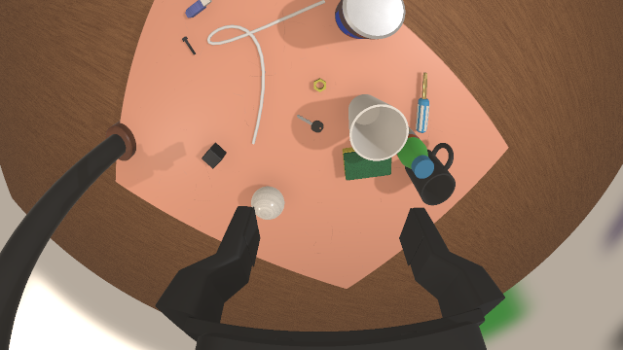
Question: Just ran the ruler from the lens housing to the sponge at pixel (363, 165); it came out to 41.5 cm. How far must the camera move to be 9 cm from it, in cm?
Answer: It works out to 32.5 cm.

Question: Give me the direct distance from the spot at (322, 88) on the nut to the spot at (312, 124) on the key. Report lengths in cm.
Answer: It comes to 6.8 cm.

